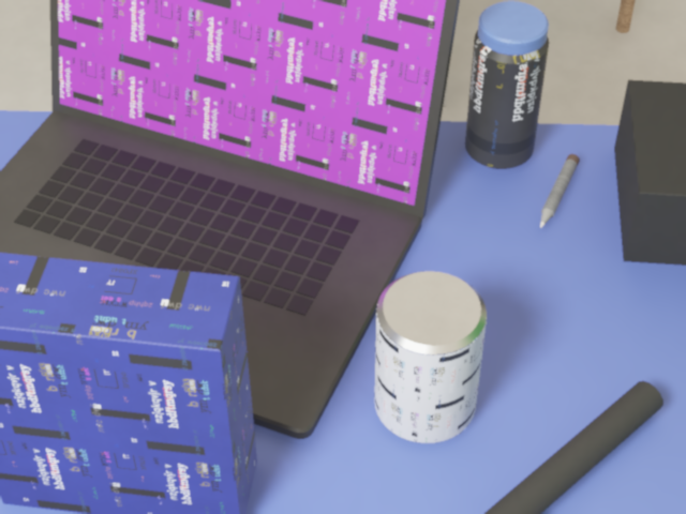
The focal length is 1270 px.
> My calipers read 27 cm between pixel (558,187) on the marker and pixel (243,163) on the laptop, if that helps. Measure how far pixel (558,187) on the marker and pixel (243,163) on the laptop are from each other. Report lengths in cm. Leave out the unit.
27
